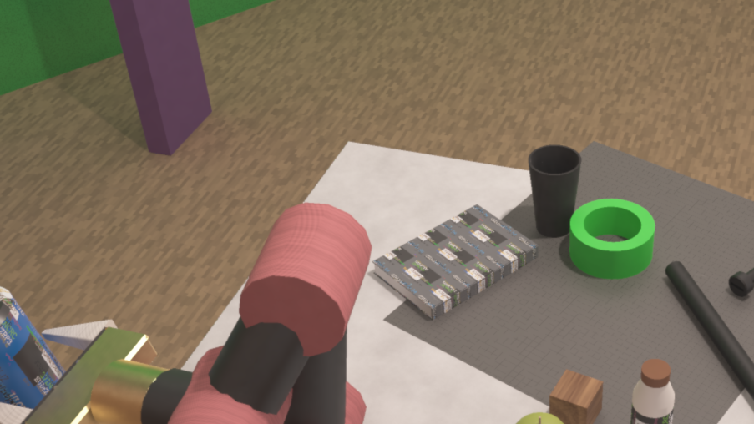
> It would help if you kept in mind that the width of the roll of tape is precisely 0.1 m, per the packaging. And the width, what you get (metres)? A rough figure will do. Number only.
0.1
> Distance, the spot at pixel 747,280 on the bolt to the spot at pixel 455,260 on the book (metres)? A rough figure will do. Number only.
0.4
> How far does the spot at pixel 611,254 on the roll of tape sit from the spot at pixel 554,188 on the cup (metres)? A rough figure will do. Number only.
0.1
